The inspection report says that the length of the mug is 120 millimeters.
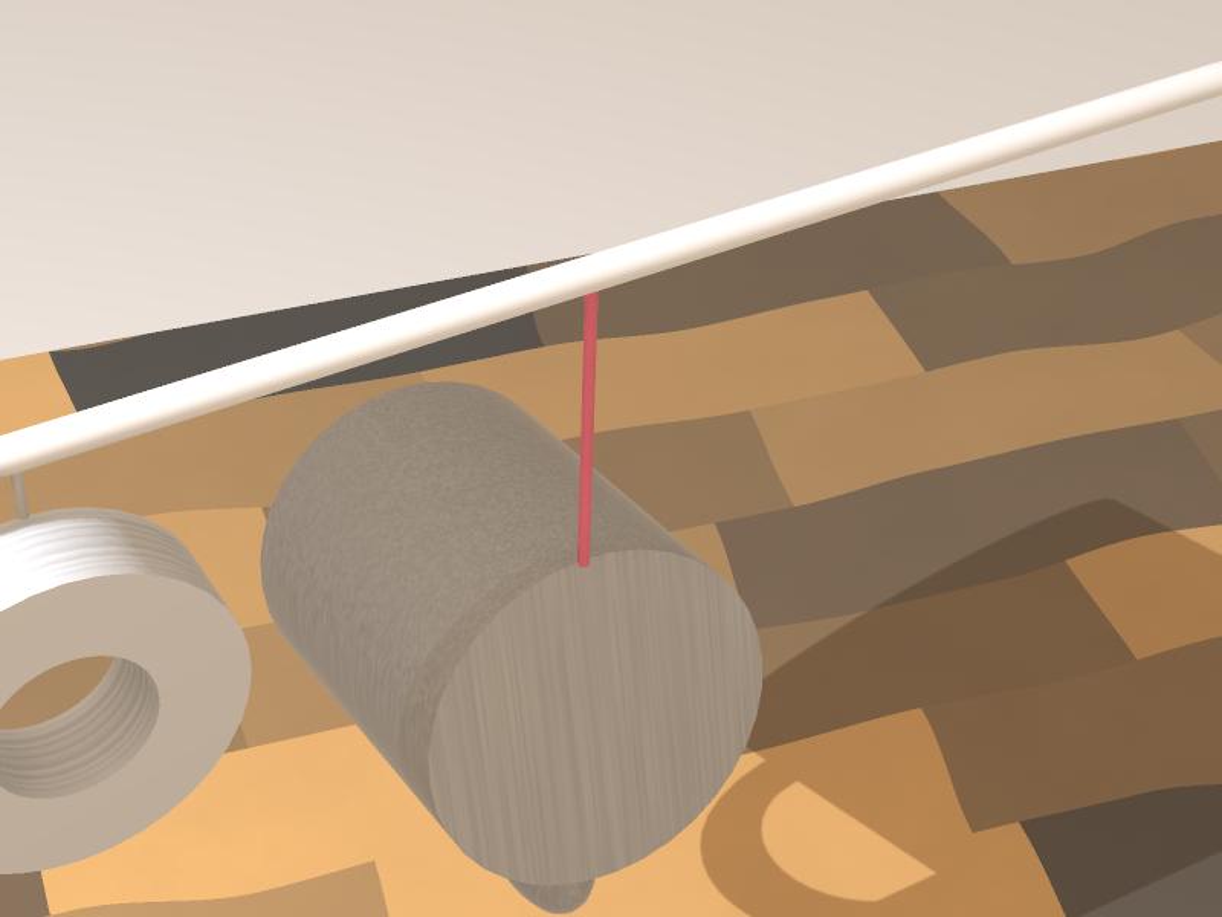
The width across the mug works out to 75 millimeters.
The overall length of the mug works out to 120 millimeters.
